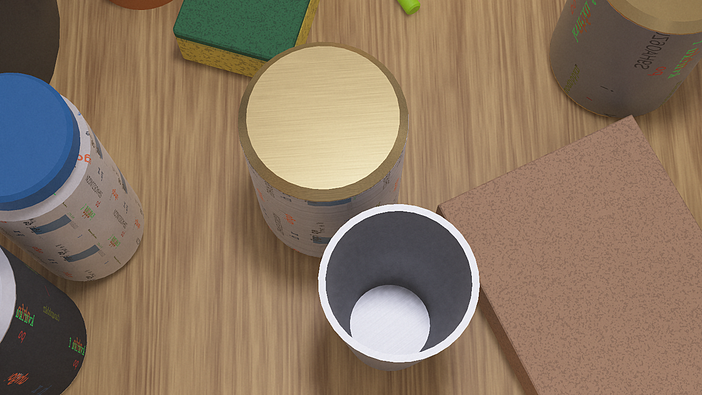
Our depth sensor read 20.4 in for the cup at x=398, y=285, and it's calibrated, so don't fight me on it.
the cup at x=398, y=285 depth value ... 20.4 in
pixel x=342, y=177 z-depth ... 16.7 in
